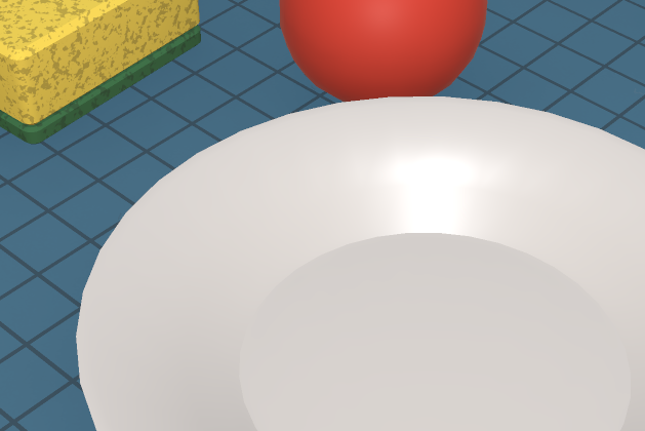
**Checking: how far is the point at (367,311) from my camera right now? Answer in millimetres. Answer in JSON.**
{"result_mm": 350}

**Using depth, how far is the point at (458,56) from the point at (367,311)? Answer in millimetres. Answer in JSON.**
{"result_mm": 87}

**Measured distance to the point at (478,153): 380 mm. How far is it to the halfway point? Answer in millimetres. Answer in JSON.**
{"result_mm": 190}

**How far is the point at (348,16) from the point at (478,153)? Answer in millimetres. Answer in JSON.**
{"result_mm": 51}

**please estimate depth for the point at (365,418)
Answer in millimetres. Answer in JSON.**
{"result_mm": 324}

